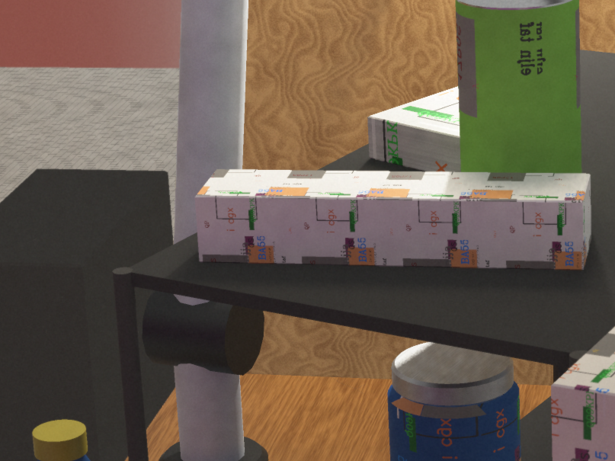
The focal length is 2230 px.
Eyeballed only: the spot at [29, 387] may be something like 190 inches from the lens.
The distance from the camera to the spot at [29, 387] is 131.1 inches.
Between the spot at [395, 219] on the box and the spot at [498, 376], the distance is 8.5 inches.
